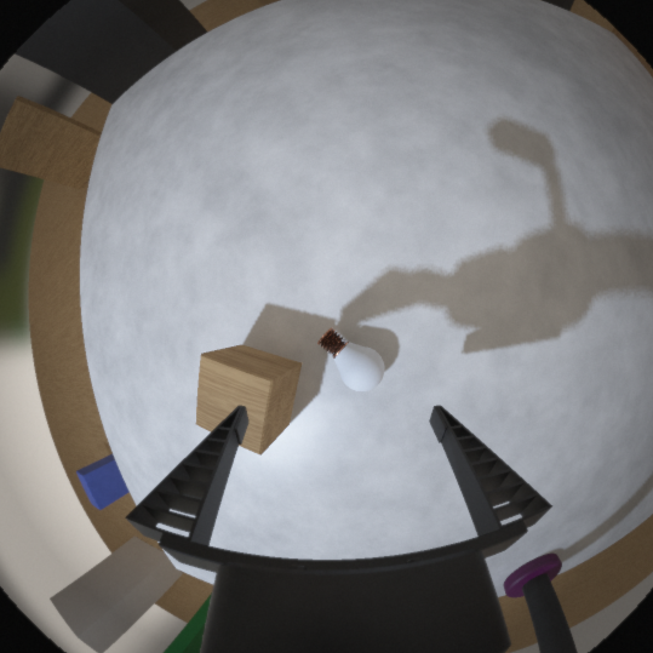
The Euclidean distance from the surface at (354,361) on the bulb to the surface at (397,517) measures 6.9 inches.
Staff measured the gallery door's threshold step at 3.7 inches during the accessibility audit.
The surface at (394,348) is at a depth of 7.7 inches.
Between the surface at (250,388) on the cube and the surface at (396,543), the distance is 9.2 inches.
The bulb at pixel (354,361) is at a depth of 6.8 inches.
